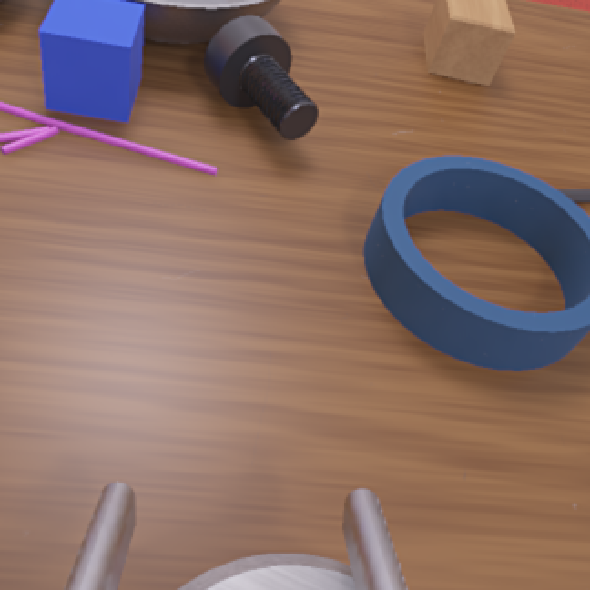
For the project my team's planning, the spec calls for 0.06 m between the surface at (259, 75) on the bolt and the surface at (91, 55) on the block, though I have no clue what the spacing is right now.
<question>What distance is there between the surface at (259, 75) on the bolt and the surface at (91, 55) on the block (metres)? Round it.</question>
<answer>Roughly 0.07 m.</answer>
